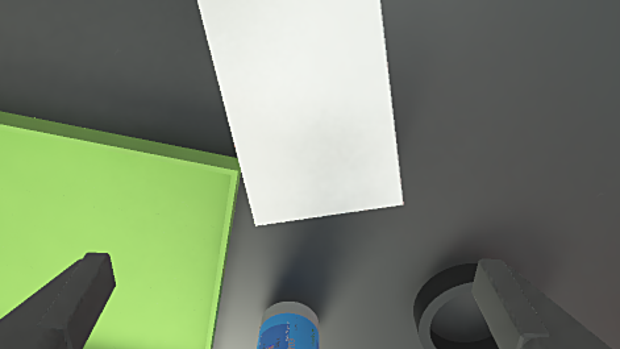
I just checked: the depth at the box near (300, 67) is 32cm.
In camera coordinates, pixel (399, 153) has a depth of 41cm.
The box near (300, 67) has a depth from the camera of 32cm.
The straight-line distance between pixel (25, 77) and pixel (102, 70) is 7cm.
